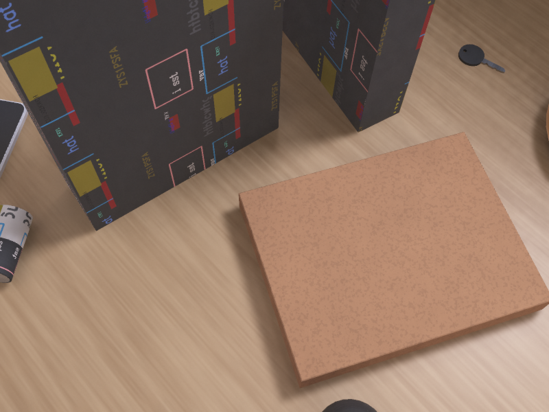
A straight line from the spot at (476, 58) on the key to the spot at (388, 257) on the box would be 27 cm long.
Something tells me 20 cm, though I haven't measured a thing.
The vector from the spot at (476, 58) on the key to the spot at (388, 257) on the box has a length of 27 cm.
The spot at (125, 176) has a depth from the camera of 56 cm.
